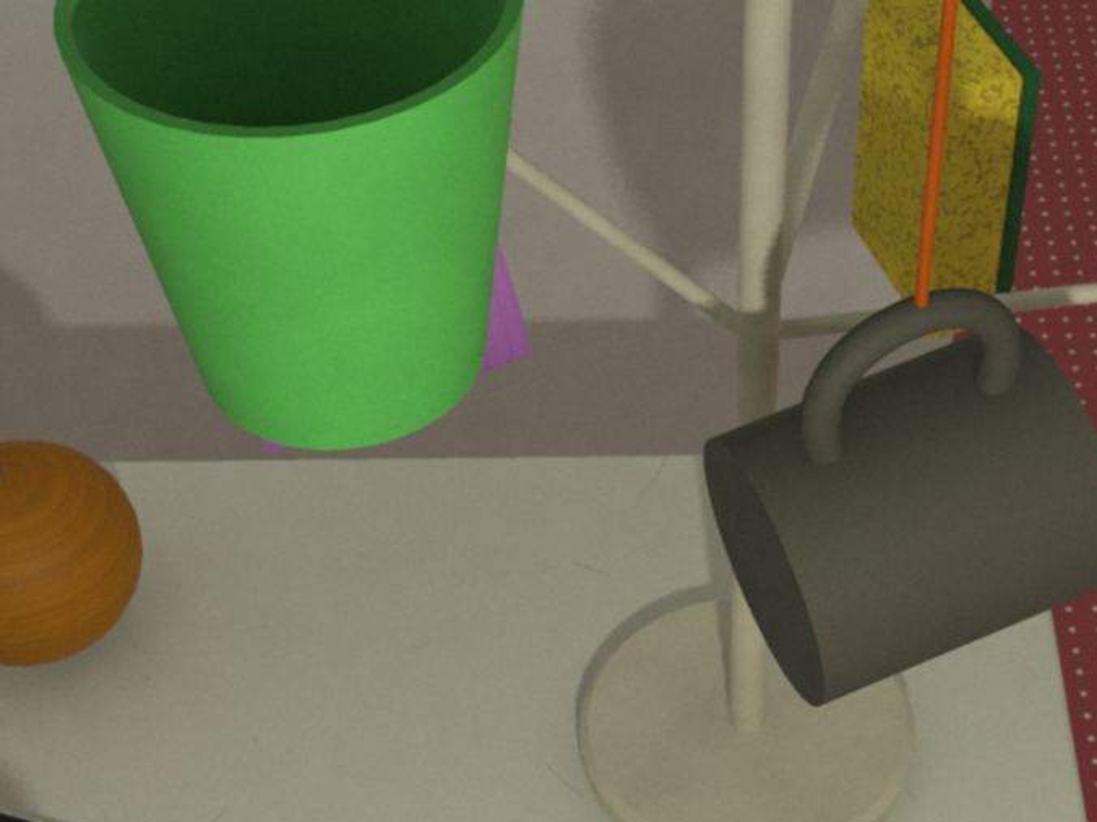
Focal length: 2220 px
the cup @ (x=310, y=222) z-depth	39.1 centimetres
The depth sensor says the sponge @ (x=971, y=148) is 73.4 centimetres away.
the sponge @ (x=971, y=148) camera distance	73.4 centimetres
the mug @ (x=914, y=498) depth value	53.5 centimetres
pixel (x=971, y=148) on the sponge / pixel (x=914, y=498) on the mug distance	23.4 centimetres
